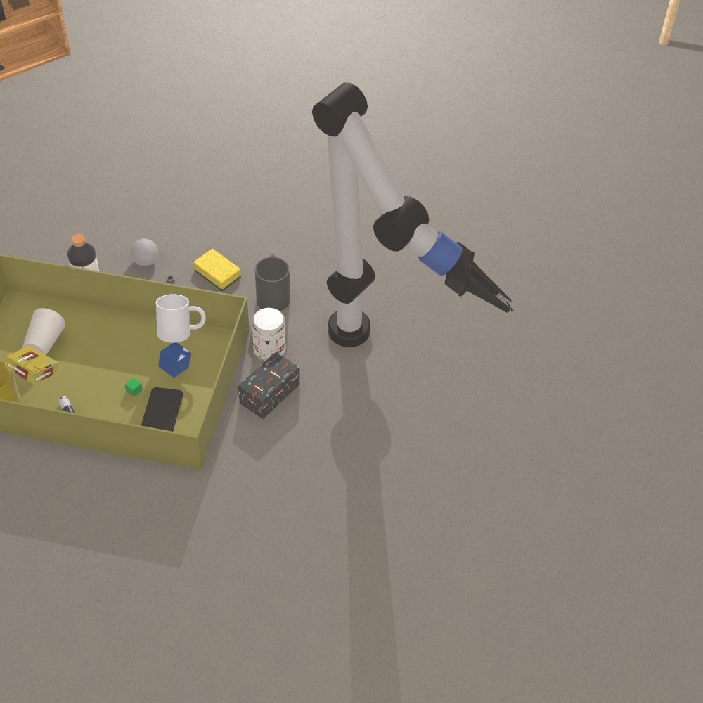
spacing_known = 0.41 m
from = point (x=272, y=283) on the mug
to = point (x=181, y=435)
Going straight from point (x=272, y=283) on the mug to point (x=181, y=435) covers 0.41 m.
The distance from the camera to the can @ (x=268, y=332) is 2.36 m.
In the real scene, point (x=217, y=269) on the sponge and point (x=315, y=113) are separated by 0.58 m, point to point.
